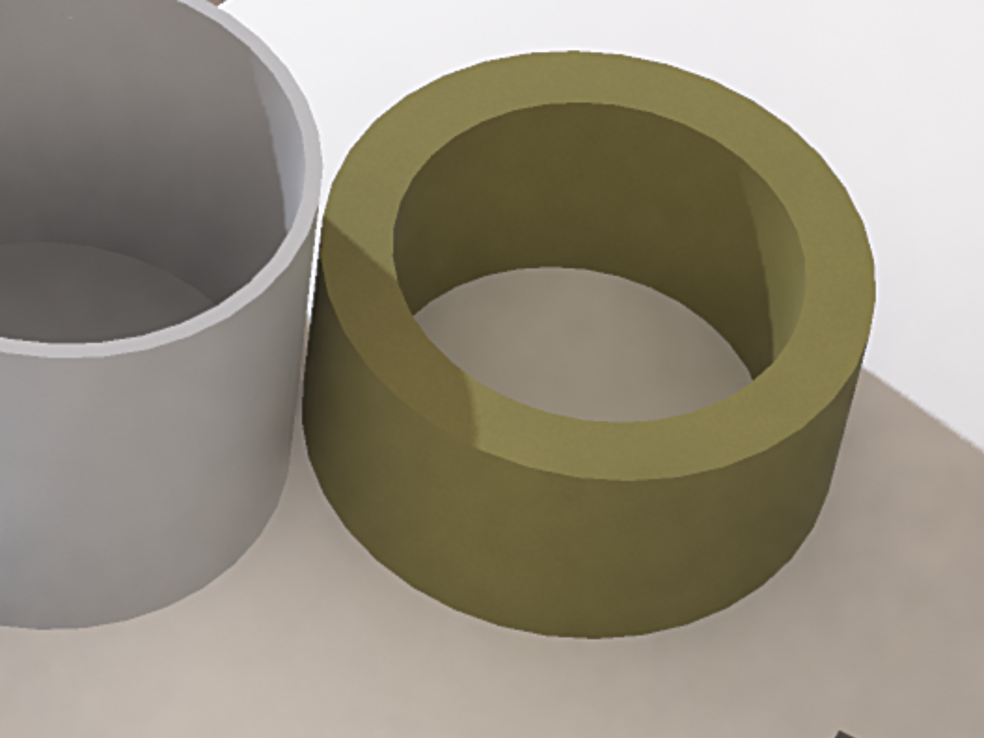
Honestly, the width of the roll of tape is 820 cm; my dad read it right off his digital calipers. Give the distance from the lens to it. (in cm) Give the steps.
820 cm can't be right, so I'll go by the picture.
Actual span ≈ 9.9 cm
Edges: (313, 288), (851, 401)
Span in pixels = sqrt((851 - 313)^2 + (401 - 288)^2) = 550 px
Focal length ≈ 4790 px
Distance from the camera = focal length * actual span / span in pixels = 4790 * 9.9 / 550 = 86.2 cm
